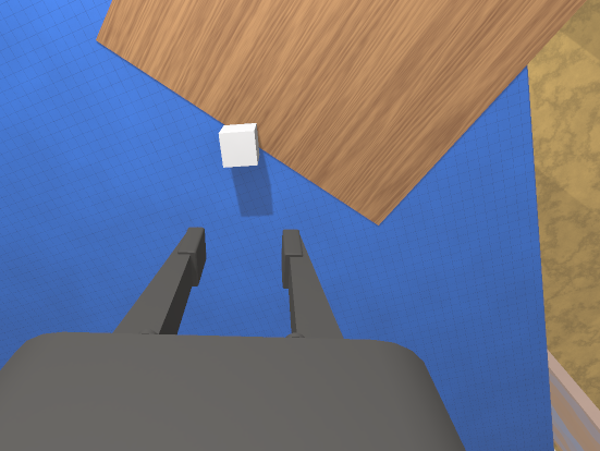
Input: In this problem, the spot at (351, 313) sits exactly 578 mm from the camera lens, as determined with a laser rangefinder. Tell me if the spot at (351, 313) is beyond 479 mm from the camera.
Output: yes
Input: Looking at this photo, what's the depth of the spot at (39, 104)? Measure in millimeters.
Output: It's 401 mm away.
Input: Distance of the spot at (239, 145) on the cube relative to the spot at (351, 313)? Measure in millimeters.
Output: I get 324 mm.
